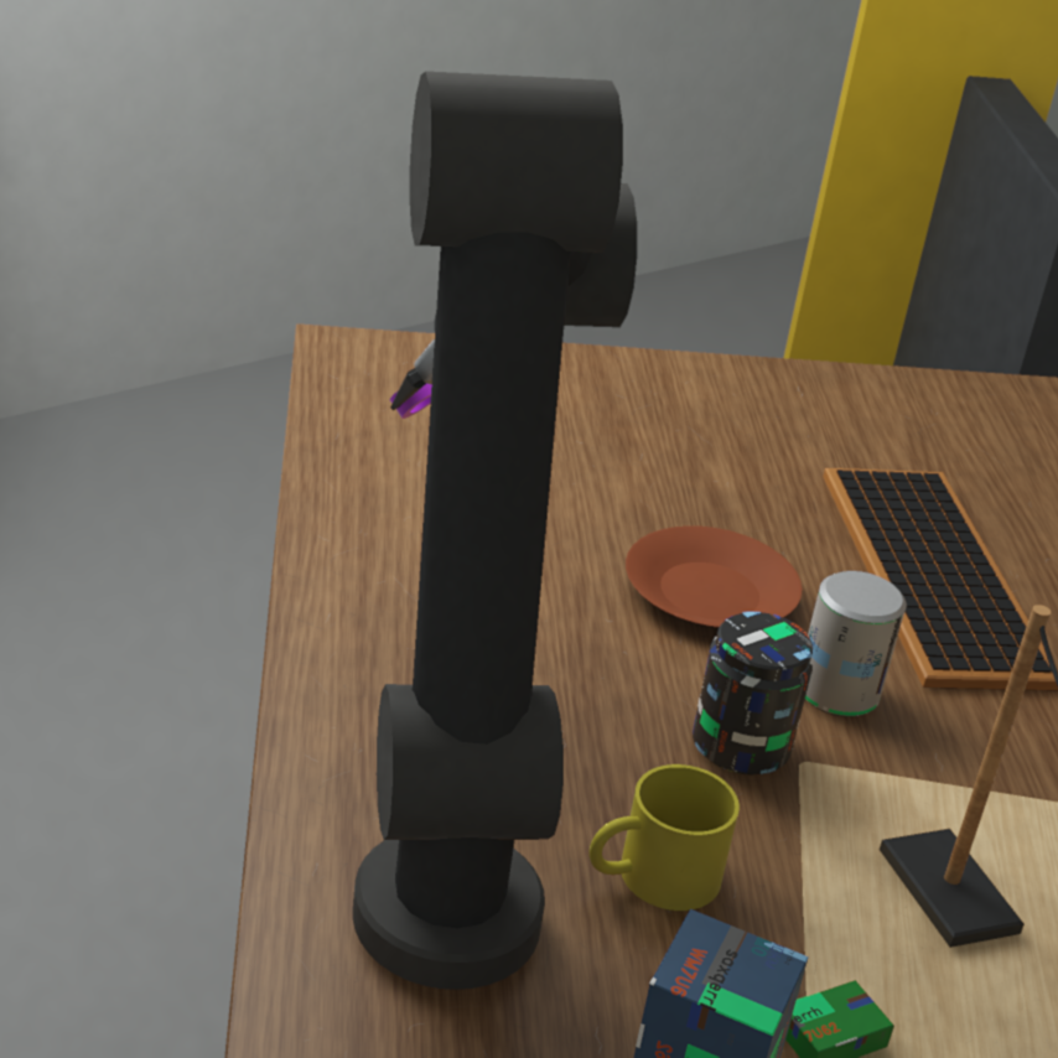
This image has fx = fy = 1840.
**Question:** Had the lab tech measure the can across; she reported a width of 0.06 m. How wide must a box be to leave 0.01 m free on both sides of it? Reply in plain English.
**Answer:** Going by the figure you gave, it's 0.08 m.

